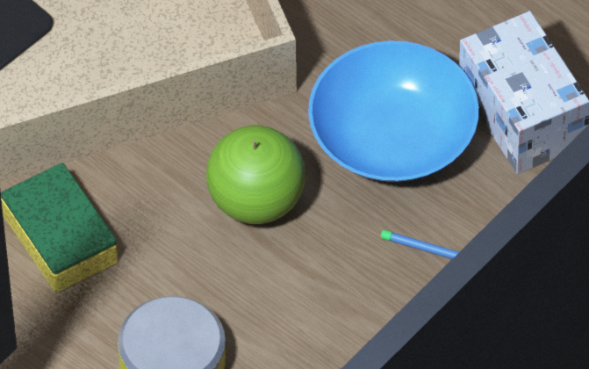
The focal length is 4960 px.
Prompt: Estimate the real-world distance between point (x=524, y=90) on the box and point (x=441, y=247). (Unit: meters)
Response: approximately 0.14 m

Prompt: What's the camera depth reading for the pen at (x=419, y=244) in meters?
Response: approximately 4.01 m

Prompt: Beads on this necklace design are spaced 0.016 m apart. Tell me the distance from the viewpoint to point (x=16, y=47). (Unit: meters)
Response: approximately 4.12 m

